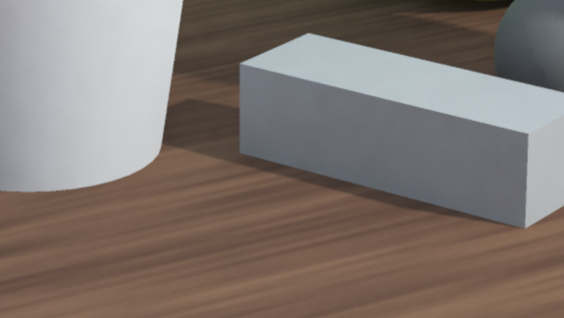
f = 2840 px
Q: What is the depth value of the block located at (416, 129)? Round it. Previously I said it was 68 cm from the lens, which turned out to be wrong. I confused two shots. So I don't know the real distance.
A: about 59 cm
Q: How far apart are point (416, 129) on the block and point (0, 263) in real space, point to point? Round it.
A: about 9 cm
